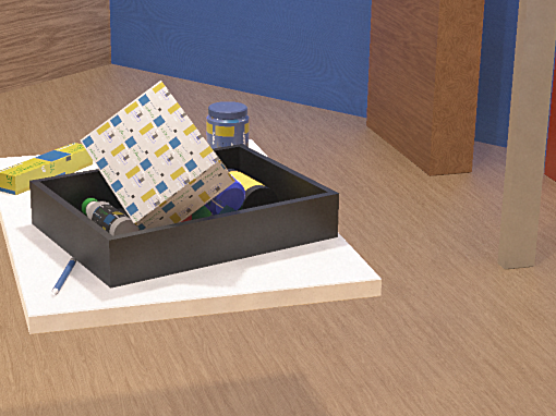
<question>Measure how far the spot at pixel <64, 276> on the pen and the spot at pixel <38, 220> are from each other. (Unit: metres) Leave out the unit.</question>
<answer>0.22</answer>
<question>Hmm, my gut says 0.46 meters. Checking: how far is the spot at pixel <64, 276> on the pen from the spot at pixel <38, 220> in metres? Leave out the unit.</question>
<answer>0.22</answer>
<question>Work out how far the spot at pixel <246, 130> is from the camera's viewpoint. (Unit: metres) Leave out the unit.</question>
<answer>2.29</answer>
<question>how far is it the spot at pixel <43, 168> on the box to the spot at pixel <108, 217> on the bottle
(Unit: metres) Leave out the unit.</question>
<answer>0.31</answer>
